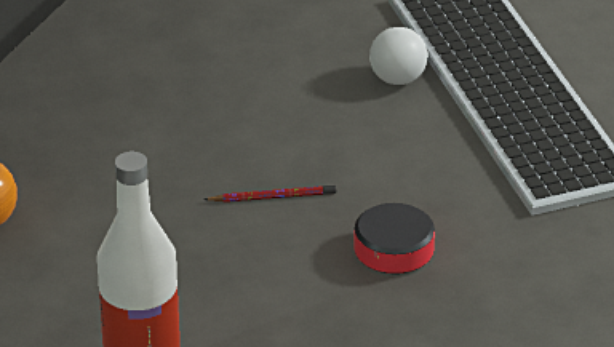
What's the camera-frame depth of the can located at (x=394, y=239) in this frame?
It's roughly 2.73 m from the lens.
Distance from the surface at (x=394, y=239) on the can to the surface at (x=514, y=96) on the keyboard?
My estimate is 0.31 m.
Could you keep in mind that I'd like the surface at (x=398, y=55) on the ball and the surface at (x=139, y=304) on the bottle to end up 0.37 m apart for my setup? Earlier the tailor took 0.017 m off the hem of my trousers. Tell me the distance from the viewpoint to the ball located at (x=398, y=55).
Depth: 2.96 m.
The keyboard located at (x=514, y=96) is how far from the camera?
Its depth is about 2.96 m.
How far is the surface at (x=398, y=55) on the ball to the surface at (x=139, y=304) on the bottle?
I'd say 0.62 m.
